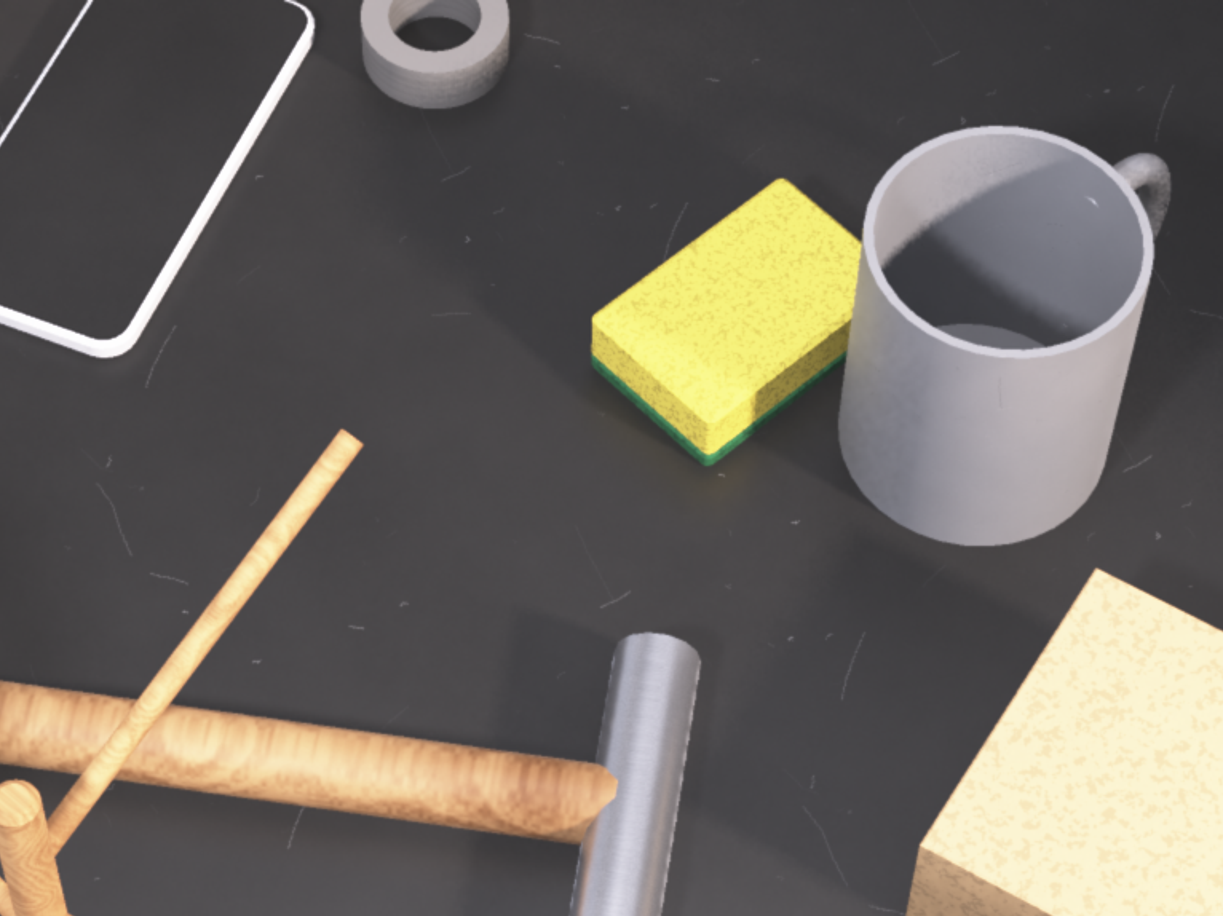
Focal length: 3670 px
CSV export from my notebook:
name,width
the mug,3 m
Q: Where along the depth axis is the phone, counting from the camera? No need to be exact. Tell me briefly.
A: Depth: 49 in.
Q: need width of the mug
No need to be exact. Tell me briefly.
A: I think there's been a mix-up: it looks like 3 in, not 3 m.
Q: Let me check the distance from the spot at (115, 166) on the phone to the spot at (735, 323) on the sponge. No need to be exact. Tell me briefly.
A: My estimate is 9 in.
